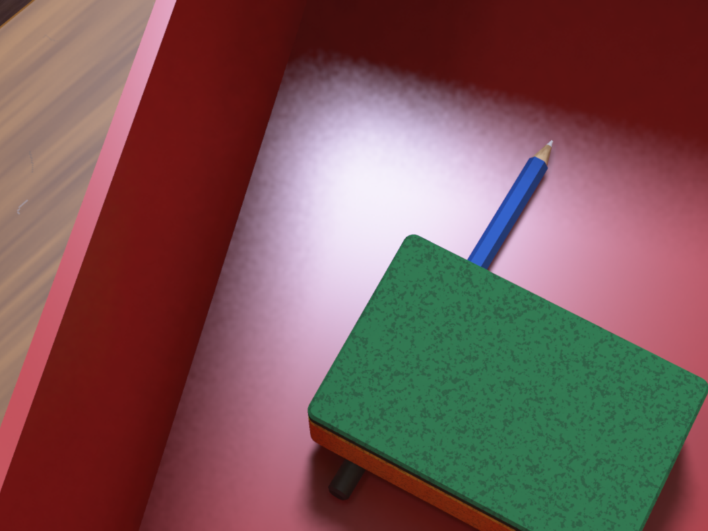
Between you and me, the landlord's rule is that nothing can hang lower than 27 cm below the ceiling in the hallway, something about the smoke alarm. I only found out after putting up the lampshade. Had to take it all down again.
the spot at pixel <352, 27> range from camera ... 56 cm.
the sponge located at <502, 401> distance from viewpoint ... 46 cm.
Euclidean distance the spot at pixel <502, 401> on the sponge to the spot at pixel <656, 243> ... 10 cm.
